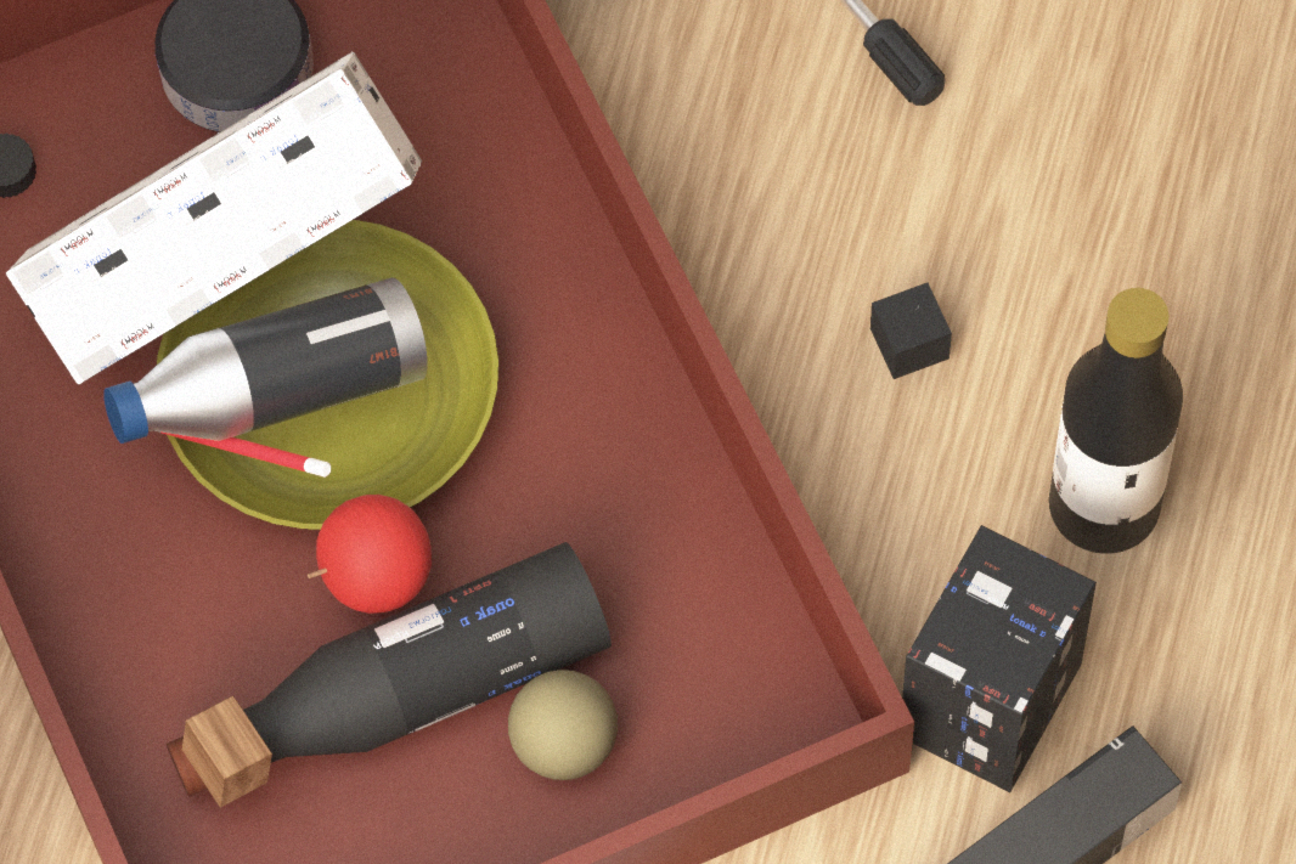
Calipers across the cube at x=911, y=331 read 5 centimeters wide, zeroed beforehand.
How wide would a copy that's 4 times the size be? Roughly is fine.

20 centimeters

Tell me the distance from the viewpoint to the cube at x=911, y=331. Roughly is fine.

326 centimeters

